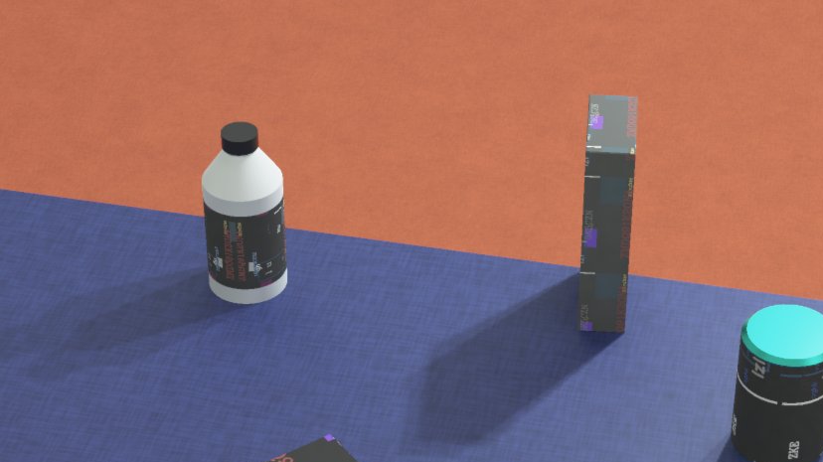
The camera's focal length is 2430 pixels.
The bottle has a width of 7 centimeters.
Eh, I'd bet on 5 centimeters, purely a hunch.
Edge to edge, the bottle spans 7 centimeters.
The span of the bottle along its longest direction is 16 centimeters.
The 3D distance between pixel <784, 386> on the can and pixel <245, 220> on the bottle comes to 47 centimeters.
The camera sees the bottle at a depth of 196 centimeters.
